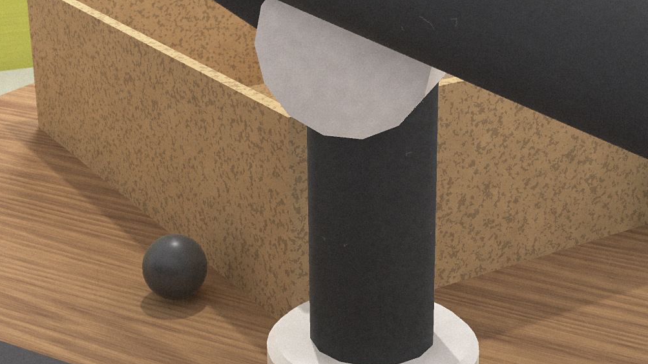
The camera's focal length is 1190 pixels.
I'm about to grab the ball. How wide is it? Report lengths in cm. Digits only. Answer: 3.6
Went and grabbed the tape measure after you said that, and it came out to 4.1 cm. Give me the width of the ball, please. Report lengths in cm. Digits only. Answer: 4.1
